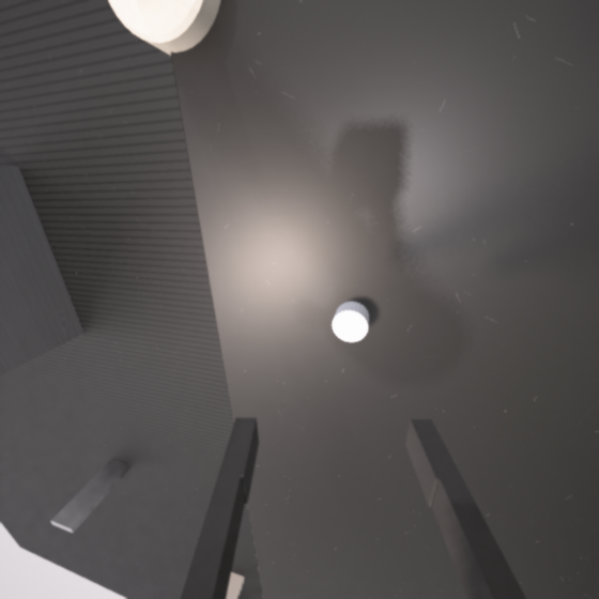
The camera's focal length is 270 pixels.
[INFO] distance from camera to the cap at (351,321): 23.9 cm
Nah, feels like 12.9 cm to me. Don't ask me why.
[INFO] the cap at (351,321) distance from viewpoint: 23.9 cm
